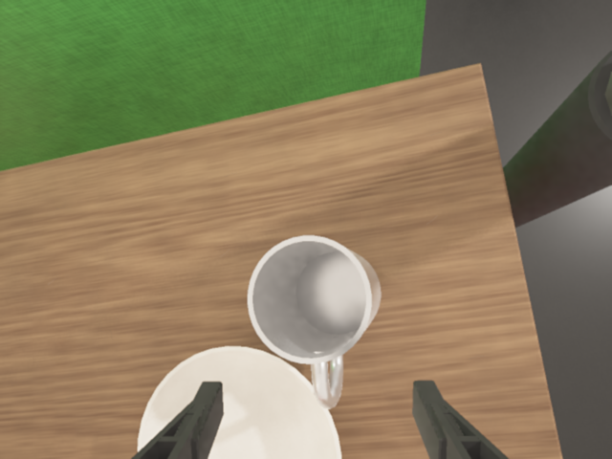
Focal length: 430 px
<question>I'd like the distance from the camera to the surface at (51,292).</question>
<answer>41.6 cm</answer>
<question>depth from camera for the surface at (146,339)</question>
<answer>38.9 cm</answer>
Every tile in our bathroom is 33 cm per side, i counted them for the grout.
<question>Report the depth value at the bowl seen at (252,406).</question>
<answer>35.8 cm</answer>
